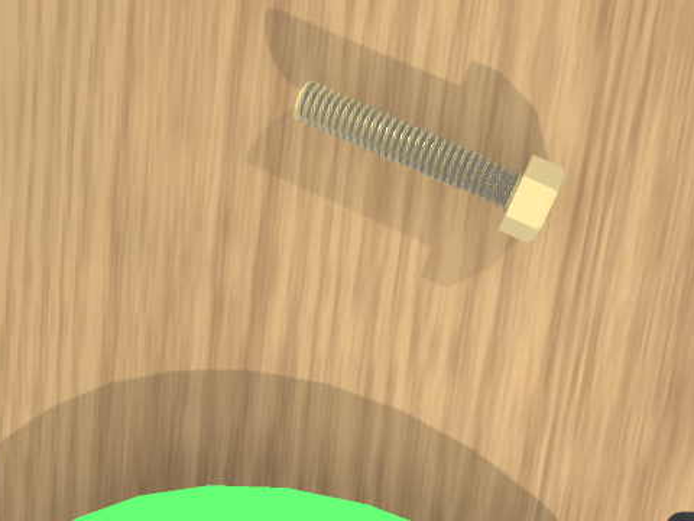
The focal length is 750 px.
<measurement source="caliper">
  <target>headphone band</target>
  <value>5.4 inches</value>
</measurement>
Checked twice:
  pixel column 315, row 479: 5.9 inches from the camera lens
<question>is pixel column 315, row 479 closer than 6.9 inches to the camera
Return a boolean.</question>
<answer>True</answer>
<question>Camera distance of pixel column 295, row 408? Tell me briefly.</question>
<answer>Pixel column 295, row 408 has a depth from the camera of 5.8 inches.</answer>
